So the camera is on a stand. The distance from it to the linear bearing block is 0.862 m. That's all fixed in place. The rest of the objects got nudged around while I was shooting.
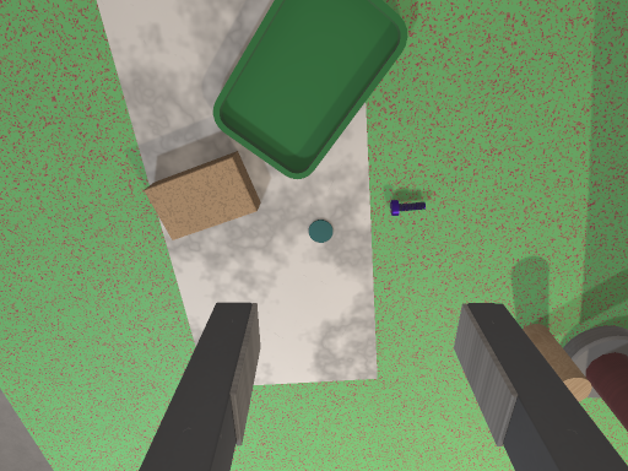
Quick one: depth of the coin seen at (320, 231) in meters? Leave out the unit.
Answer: 0.399
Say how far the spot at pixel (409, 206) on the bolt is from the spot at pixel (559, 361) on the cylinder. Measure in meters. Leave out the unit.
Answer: 0.212
